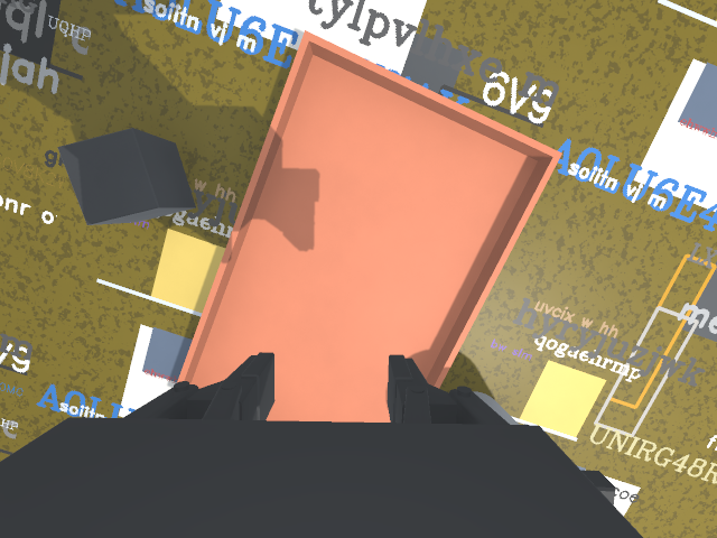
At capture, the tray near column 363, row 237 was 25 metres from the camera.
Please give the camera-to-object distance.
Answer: Roughly 0.252 metres. The 25 metres figure must have the wrong number or unit.
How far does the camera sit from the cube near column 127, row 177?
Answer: The cube near column 127, row 177 sits about 0.201 metres away.
